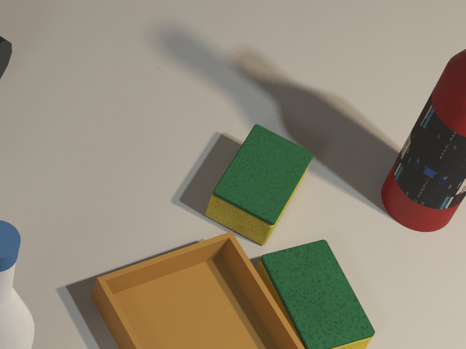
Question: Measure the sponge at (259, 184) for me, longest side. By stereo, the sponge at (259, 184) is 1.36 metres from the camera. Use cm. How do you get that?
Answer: Distance from the camera = 136.0 cm (from the question)
Edges: (232, 229), (284, 138)
Size in pixels = sqrt((284 - 232)^2 + (229 - 138)^2) = 105 px
Focal length: about 1430 px
Real size = distance from the camera * size in pixels / focal length = 136.0 * 105 / 1430 = 10.0 cm
